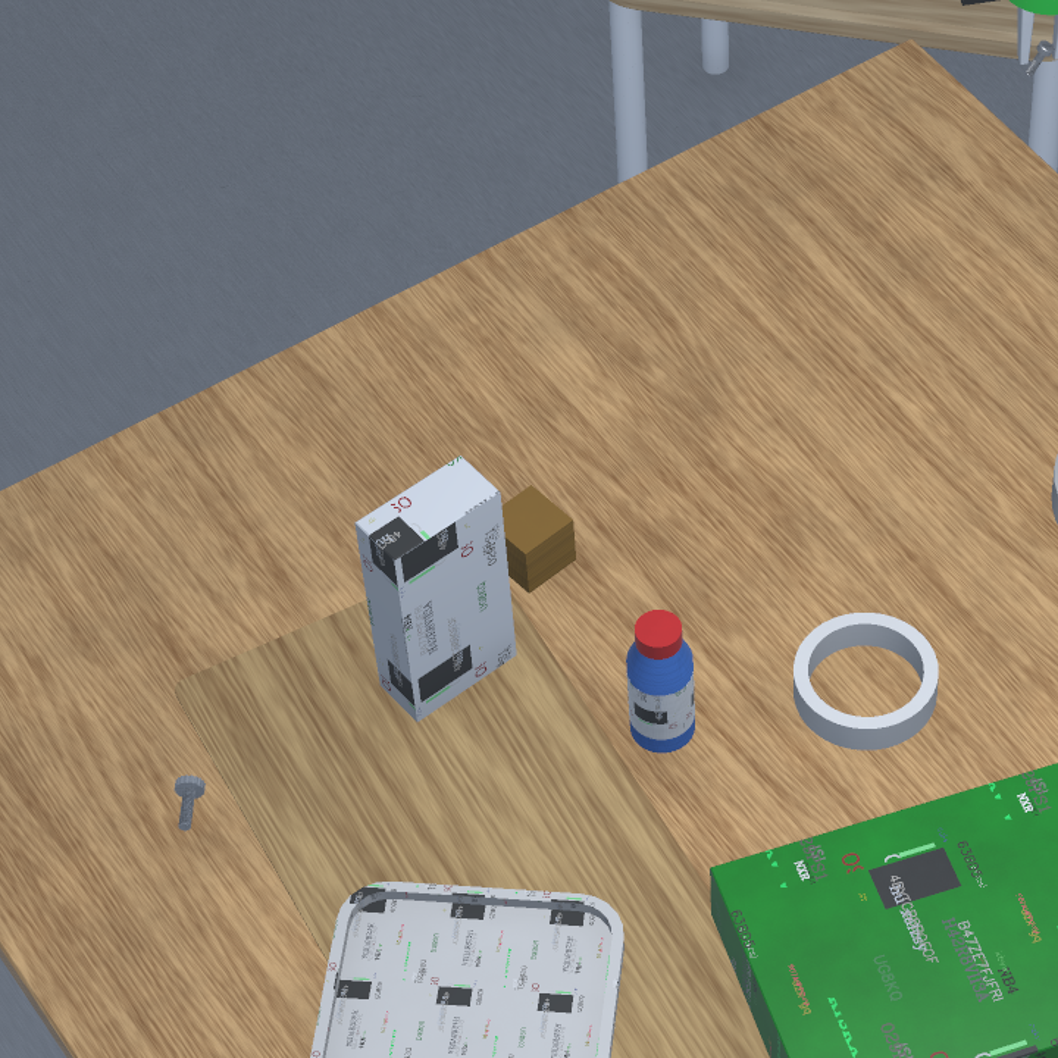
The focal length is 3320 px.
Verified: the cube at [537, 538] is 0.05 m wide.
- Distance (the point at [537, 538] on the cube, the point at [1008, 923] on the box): 0.45 m
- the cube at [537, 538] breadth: 0.05 m
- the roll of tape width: 0.1 m
